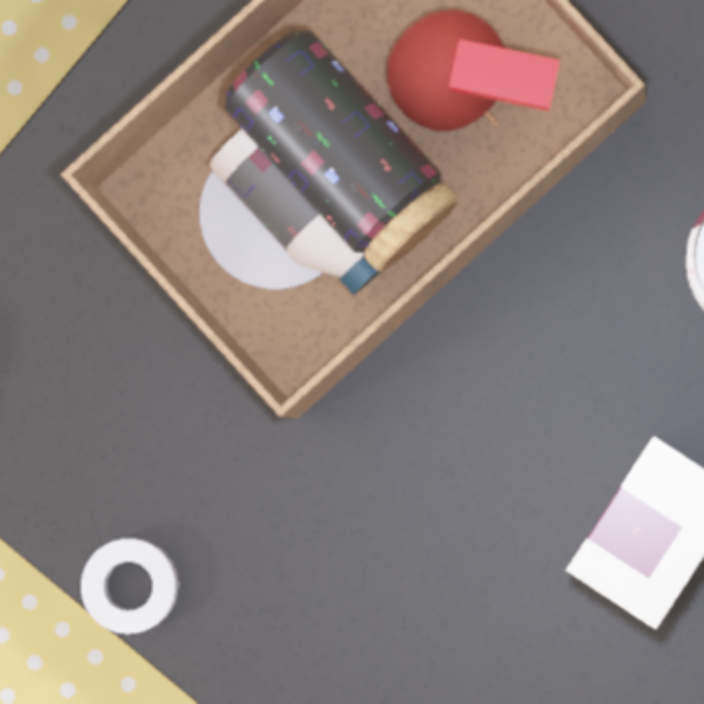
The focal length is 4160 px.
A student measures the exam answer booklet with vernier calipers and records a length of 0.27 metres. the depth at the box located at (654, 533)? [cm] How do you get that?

Real size ≈ 9.4 cm
Edges: (611, 599), (698, 466)
Size in the image = √((698 - 611)² + (599 - 466)²) = 159 px
Depth = focal length · real size / size in the image = 4160 · 9.4 / 159 = 245.9 cm
